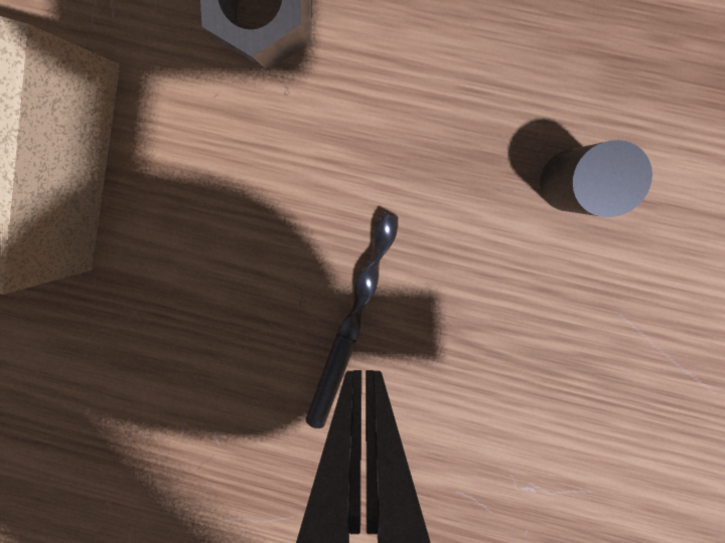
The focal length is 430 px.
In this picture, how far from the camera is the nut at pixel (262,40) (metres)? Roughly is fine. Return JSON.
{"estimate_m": 0.11}
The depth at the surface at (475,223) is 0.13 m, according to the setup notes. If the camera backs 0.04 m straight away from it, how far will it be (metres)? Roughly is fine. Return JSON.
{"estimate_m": 0.17}
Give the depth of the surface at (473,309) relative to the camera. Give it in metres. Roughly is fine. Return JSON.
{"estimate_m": 0.14}
